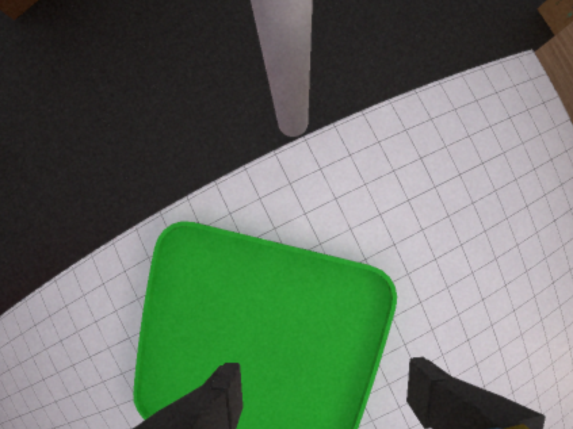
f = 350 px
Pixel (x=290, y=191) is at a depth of 13 in.
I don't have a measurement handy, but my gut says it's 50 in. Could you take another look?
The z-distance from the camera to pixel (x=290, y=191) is 13 in.
